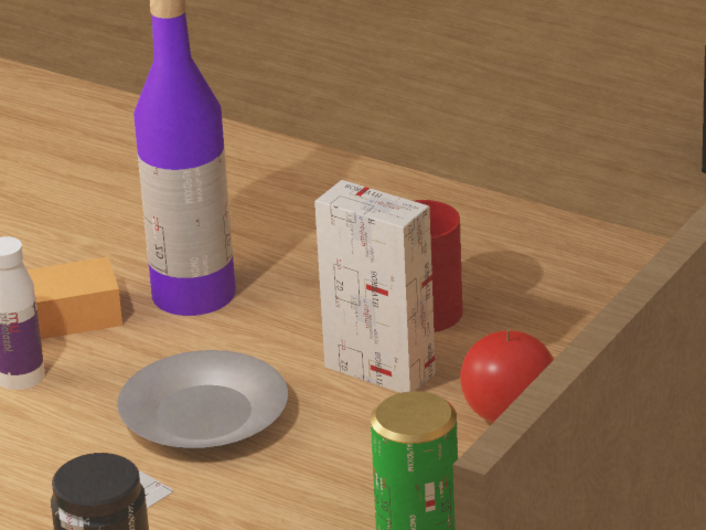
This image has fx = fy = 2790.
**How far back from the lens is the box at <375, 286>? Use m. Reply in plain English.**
2.32 m or so.

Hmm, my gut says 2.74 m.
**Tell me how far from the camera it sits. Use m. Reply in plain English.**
I'd say 2.32 m.

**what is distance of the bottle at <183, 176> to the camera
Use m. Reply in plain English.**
2.4 m, roughly.

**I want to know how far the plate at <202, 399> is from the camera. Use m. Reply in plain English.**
Around 2.36 m.

